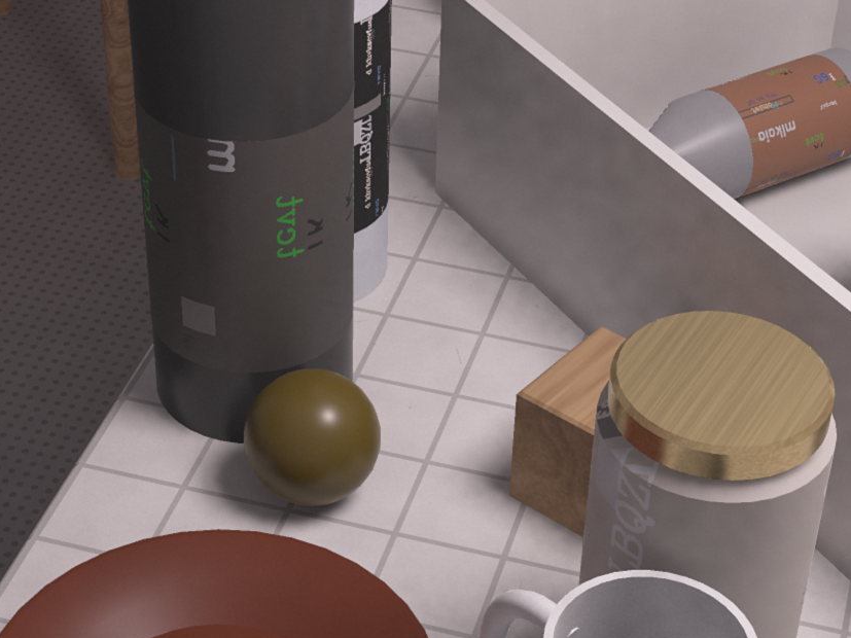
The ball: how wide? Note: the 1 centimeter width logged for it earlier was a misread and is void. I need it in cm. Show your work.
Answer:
Depth: about 83.5 cm
Endpoints: (244, 437), (380, 437)
Span in the image = 380 - 244 = 136 px
Focal length: about 2050 px
Physical span = depth * span in the image / focal length = 83.5 * 136 / 2050 = 5.5 cm
